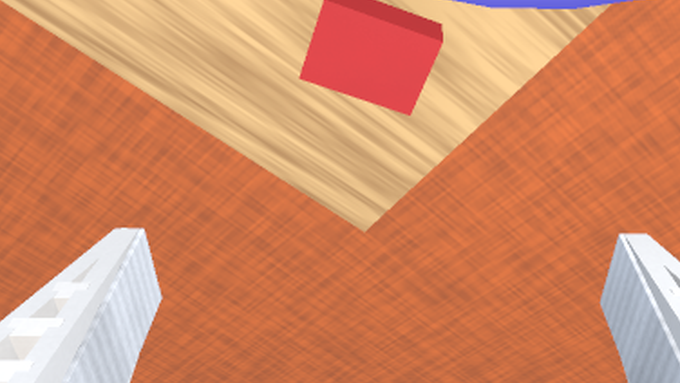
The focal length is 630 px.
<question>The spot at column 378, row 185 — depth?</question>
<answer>24 cm</answer>
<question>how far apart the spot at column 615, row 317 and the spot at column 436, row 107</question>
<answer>11.7 cm</answer>
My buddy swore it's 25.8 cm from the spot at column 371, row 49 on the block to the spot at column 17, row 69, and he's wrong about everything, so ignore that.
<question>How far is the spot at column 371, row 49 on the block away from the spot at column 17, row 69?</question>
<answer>12.7 cm</answer>
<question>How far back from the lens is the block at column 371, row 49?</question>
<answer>19.1 cm</answer>
